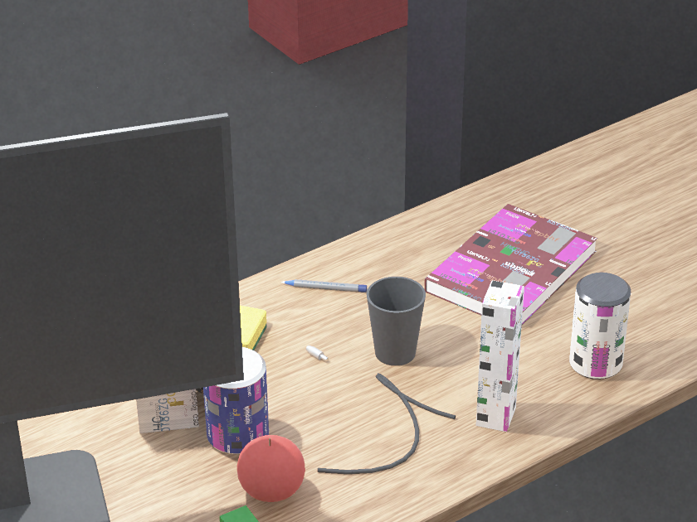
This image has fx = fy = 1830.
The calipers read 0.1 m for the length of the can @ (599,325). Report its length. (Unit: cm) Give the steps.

Real size = 10.0 cm (your figure)
There's nothing to calculate: the length is 10.0 cm.
